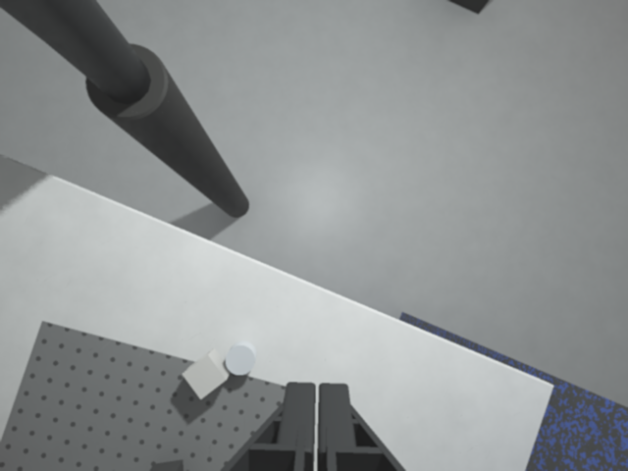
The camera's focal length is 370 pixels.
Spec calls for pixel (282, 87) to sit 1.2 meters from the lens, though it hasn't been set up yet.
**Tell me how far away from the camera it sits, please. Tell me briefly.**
Maybe 1.359 meters.

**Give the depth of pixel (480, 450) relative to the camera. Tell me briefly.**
It's about 0.436 meters away.

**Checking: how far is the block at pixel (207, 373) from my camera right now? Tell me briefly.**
That's 0.388 meters.

